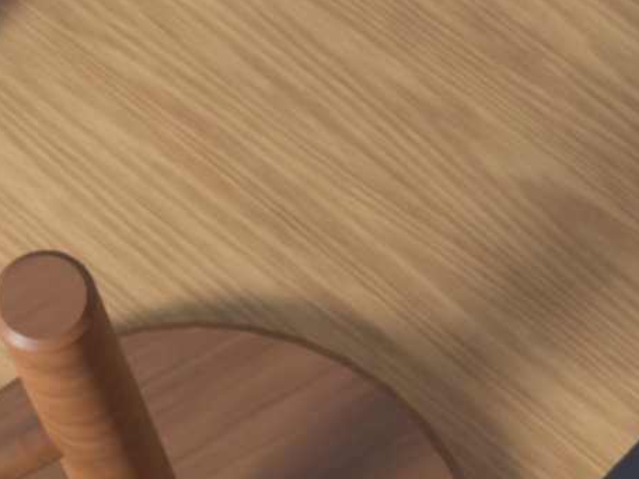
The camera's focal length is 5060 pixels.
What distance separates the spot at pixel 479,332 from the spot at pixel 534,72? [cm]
about 7.4 cm
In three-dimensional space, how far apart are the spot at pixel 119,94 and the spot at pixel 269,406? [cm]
about 10.4 cm
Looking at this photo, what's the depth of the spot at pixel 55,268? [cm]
about 106.1 cm
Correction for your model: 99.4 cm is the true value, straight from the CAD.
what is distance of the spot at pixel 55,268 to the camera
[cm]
99.4 cm
